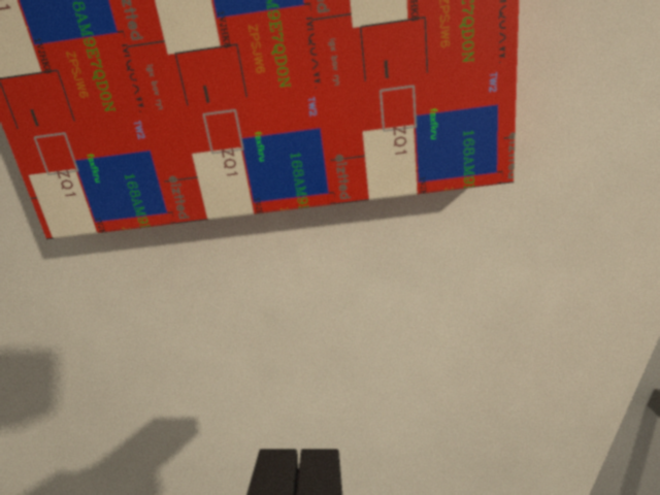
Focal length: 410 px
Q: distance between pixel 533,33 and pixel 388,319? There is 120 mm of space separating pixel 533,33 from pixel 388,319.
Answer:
120 mm
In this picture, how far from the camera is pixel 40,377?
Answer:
193 mm
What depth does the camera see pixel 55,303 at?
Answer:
179 mm
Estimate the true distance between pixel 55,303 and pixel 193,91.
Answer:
119 mm
